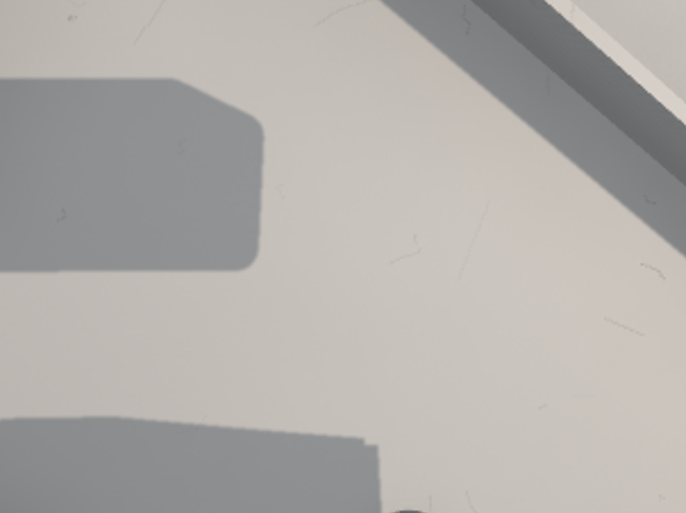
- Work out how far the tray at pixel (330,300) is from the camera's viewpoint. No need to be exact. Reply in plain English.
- Somewhere near 15 cm.
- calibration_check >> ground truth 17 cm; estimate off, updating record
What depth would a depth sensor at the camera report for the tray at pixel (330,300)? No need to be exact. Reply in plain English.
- You said it's 17 cm.
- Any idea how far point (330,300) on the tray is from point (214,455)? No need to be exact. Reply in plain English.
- 5 cm
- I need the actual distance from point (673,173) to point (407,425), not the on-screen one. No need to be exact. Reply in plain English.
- It comes to 9 cm.
